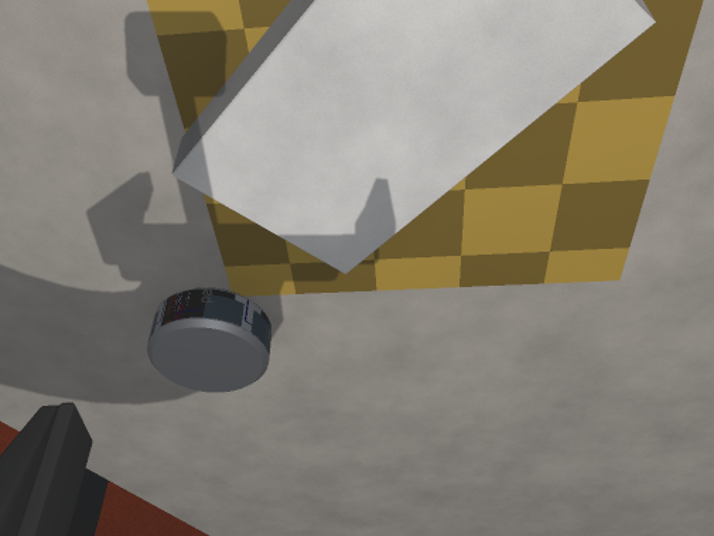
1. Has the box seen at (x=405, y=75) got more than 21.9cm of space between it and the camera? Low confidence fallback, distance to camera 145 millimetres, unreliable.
Yes.
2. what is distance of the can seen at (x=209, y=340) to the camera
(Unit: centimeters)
46.9cm, roughly.
